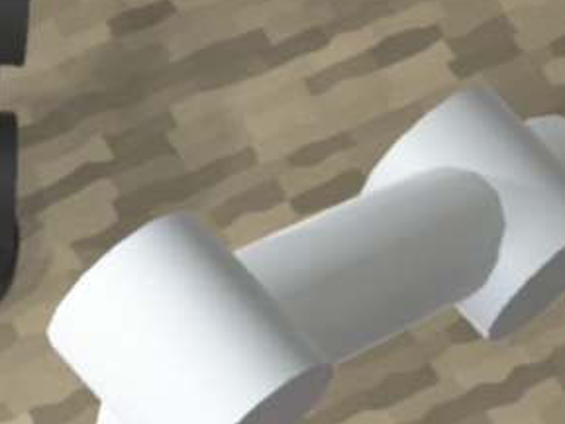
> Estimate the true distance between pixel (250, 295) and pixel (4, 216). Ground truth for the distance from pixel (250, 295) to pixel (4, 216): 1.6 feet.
1.6 feet
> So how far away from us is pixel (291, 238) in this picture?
roughly 4 feet
